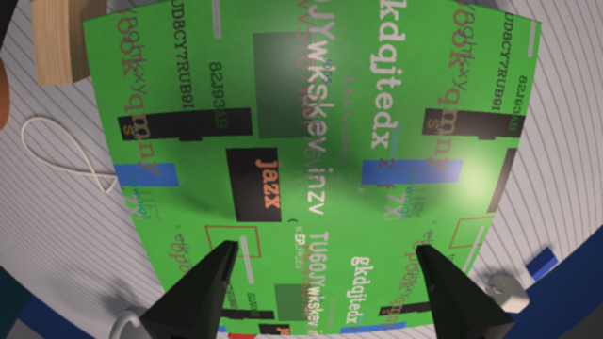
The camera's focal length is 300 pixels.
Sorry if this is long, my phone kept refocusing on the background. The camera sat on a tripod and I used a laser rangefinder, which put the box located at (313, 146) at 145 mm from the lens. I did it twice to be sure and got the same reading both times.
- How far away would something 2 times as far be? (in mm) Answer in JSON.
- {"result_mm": 290}
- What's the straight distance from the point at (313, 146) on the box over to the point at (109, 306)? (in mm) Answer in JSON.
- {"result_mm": 337}
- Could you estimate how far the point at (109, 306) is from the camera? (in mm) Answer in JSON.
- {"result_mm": 290}
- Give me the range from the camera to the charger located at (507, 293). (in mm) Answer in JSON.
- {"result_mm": 231}
